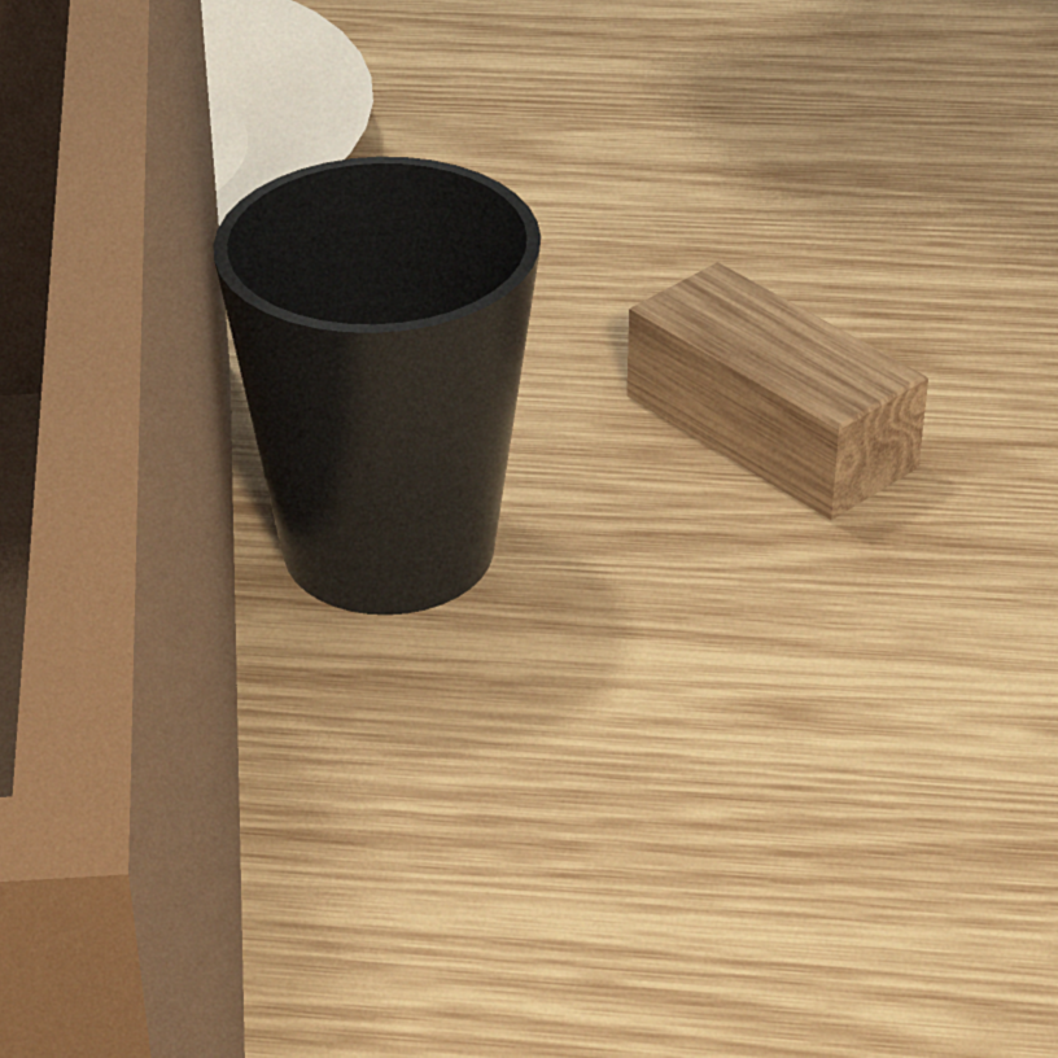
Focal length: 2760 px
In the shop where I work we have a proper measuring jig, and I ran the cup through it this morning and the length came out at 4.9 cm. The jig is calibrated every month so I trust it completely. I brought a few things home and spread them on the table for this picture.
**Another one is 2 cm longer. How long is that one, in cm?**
6.9 cm

